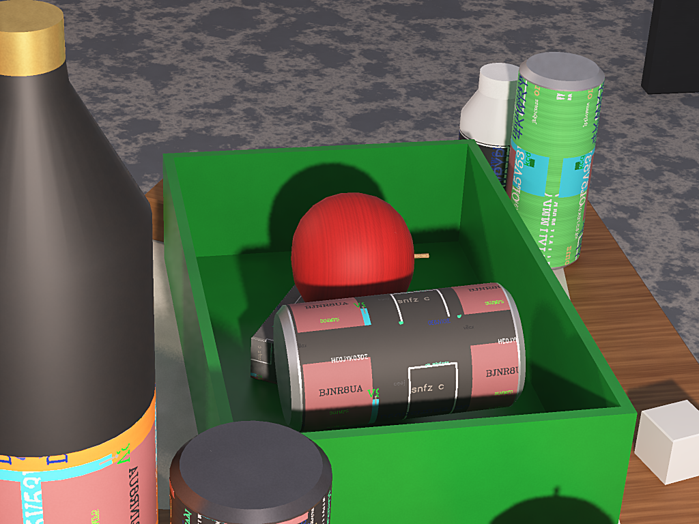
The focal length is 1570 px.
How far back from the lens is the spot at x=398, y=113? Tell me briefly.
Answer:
The camera is 3.084m from the spot at x=398, y=113.
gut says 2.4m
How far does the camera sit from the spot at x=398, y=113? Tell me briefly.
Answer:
Close to 3.084m.
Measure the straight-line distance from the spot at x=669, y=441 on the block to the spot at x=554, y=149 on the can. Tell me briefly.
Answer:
Estimated: 0.225m.
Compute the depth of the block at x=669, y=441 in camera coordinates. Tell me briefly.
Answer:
I'd estimate 0.821m.
